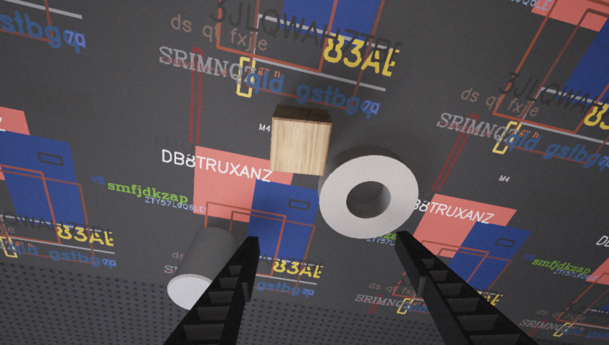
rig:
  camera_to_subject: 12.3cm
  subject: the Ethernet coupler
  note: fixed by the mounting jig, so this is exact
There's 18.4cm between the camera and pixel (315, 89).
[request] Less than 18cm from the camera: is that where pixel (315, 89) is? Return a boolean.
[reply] false
